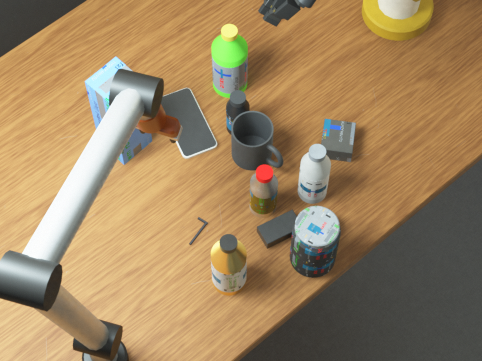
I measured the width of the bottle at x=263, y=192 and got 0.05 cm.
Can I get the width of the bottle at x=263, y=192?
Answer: About 0.05 m, going by the photo. Is 0.05 cm a typo?
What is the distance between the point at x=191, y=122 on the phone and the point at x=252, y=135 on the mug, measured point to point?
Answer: 0.12 m
